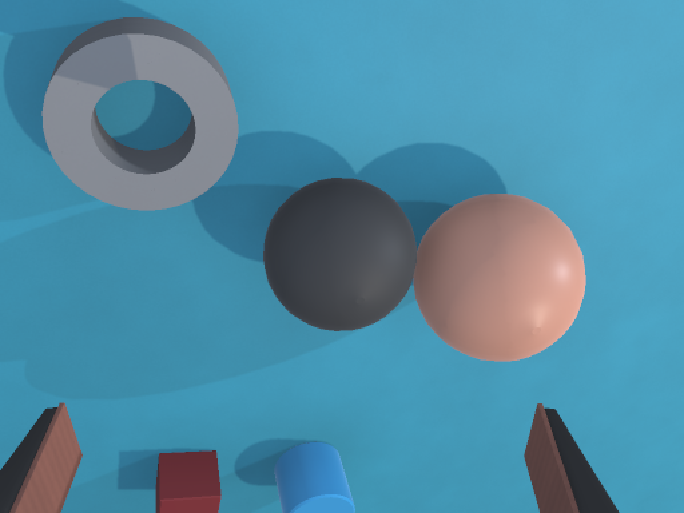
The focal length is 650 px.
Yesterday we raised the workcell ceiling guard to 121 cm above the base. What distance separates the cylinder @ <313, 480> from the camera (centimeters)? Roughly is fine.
about 32 cm

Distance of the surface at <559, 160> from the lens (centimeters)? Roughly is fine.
about 28 cm

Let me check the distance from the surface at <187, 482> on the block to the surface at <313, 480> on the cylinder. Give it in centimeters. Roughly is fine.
about 6 cm

